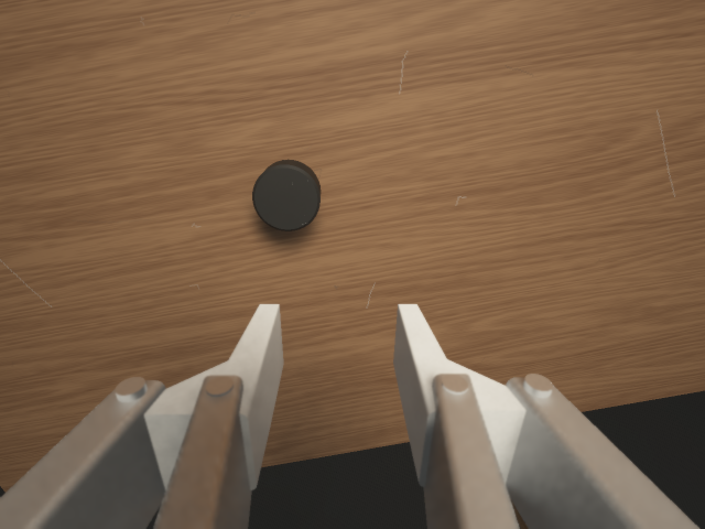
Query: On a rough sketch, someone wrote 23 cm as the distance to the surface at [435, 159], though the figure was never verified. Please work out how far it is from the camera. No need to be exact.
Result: about 21 cm
